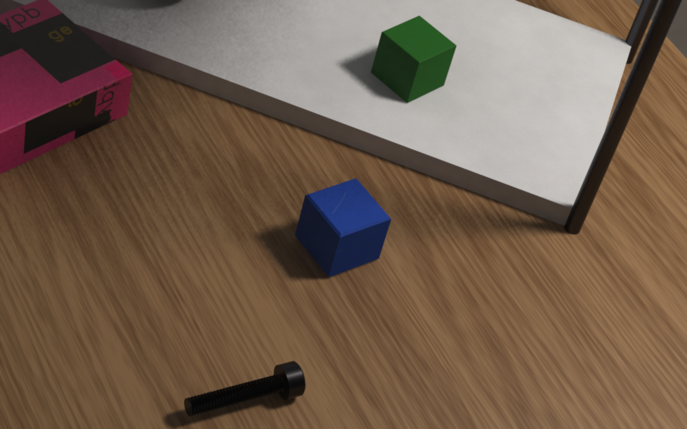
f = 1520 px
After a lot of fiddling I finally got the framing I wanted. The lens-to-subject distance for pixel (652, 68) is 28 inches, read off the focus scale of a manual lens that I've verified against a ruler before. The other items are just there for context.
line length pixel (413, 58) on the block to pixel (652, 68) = 6 inches
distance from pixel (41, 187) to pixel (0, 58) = 2 inches
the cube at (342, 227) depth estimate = 22 inches
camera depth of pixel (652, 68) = 28 inches
